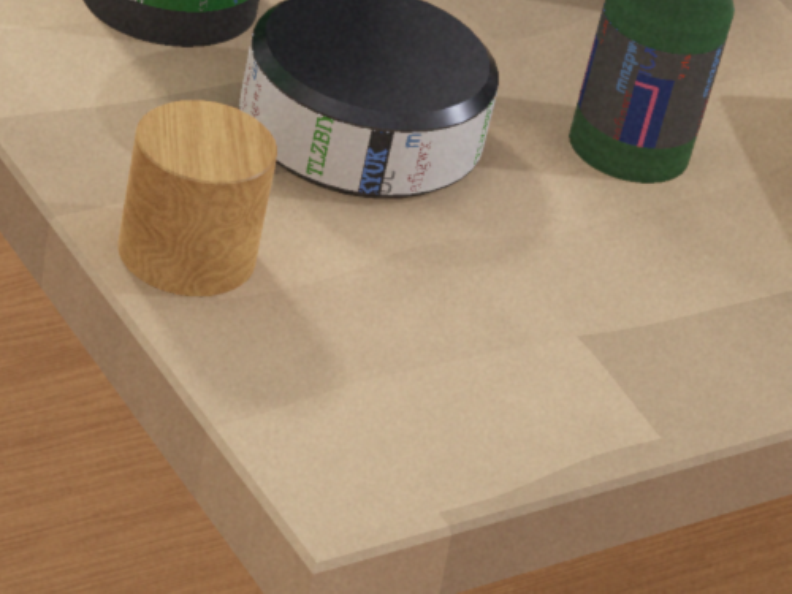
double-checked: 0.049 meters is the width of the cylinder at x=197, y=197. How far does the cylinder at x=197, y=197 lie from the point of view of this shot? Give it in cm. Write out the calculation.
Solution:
Actual size ≈ 4.9 cm, as given
Opposite edges: (128, 187), (265, 210)
Size in the image = √((265 - 128)² + (210 - 187)²) = 139 px
Focal length ≈ 2800 px
Distance = focal length · actual size / size in the image = 2800 · 4.9 / 139 = 98.7 cm
